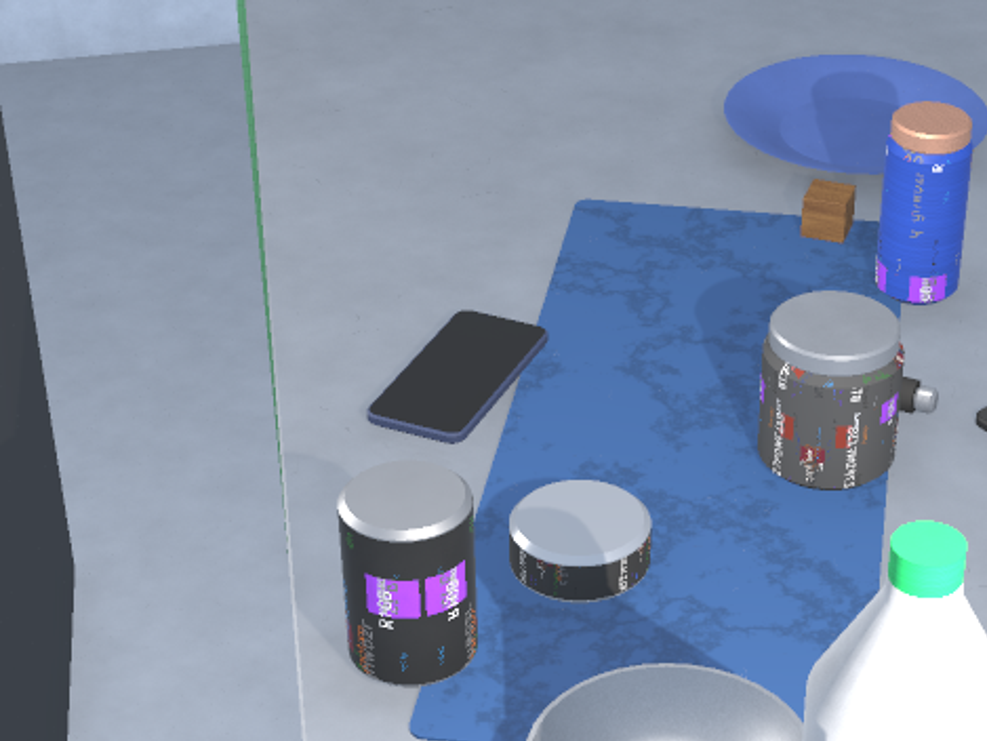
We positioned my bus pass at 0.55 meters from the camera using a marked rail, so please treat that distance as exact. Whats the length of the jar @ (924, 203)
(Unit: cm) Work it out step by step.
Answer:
Distance from the camera ≈ 163.8 cm
Edge pixels: (913, 304), (934, 101)
Span in pixels = √((934 - 913)² + (304 - 101)²) = 204 px
Focal length ≈ 2340 px
Actual span = distance from the camera · span in pixels / focal length = 163.8 · 204 / 2340 = 14.3 cm
